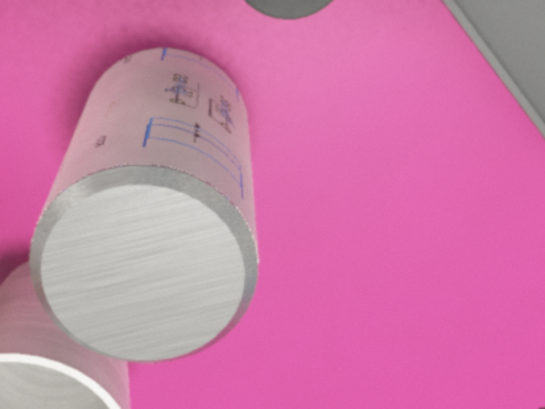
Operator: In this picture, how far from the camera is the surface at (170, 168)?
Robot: approximately 9.5 inches
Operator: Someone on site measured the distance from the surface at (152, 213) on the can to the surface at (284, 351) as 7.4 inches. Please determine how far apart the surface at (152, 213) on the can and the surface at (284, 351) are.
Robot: 7.4 inches
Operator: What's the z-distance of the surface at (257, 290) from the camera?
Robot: approximately 15.7 inches
